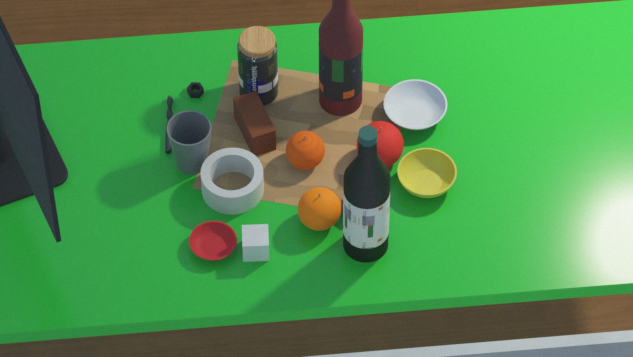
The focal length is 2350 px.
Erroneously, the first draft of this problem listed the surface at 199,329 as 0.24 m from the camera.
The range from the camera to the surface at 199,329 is 4.72 m.
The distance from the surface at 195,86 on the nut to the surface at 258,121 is 0.17 m.
